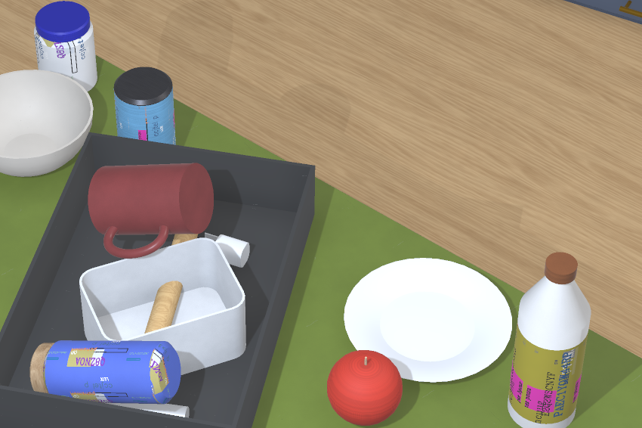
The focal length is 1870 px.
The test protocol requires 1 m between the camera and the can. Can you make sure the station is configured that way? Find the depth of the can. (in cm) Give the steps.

Real size ≈ 6.4 cm
Opposite edges: (115, 108), (173, 105)
Size in pixels = √((173 − 115)² + (108 − 105)²) = 58 px
Depth = focal length × real size / size in pixels = 1870 × 6.4 / 58 = 206.3 cm
